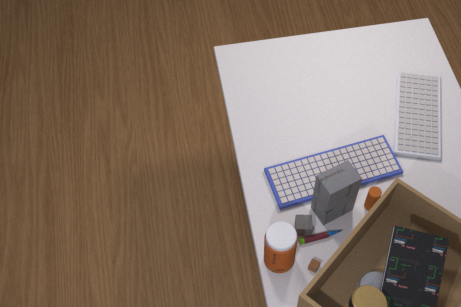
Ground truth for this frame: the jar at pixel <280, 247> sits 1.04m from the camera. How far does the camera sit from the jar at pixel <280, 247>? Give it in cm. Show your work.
Depth = 104.0 cm (given)
No estimate is needed, so the answer is 104.0 cm.
